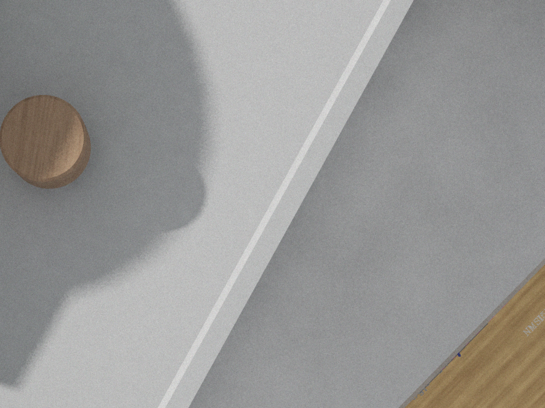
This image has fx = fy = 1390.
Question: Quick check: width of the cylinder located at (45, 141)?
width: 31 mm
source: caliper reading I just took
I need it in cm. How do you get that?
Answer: Actual size = 3.1 cm (from the question)
So the width is 3.1 cm.
